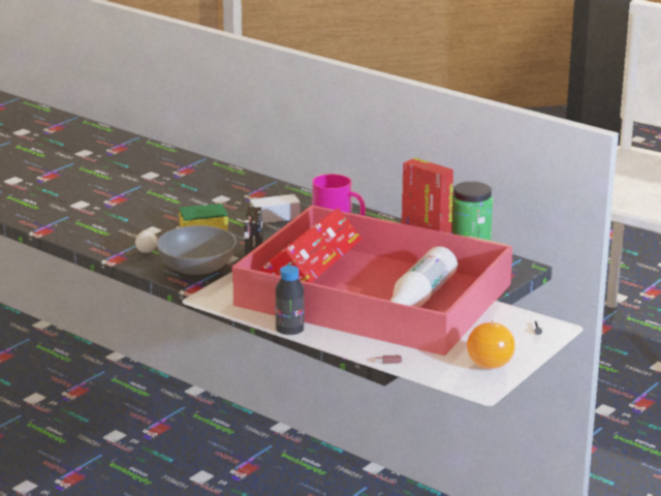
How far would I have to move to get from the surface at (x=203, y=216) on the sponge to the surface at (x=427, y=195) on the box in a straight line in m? My estimate is 0.44m.
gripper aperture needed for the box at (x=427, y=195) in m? The box at (x=427, y=195): about 0.1m.
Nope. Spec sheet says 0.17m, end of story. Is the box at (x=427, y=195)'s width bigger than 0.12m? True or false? True
